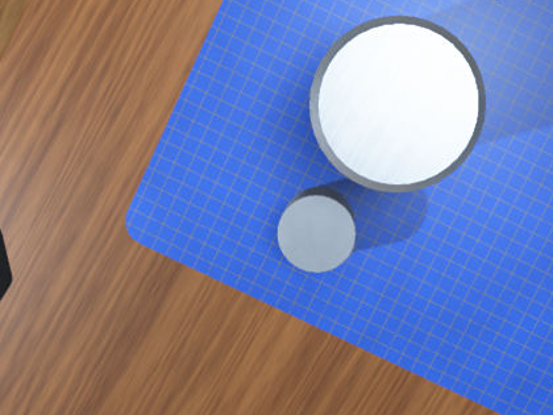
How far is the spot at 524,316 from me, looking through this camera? ~0.415 m
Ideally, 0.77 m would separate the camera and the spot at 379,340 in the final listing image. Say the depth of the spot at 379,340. ~0.424 m
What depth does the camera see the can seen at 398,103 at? ~0.295 m
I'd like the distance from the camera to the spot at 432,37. ~0.289 m
